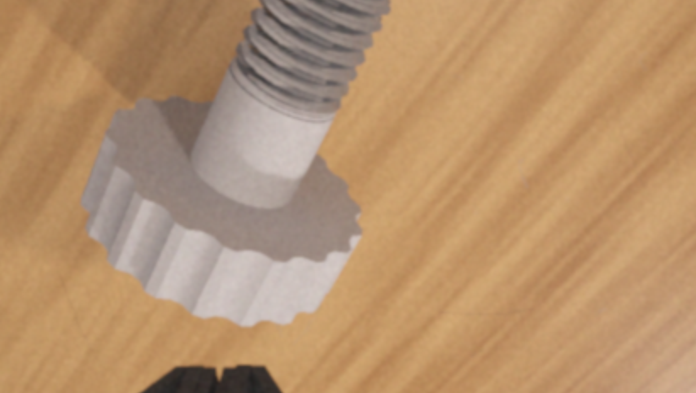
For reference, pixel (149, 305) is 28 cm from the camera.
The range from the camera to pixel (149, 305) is 28 cm.
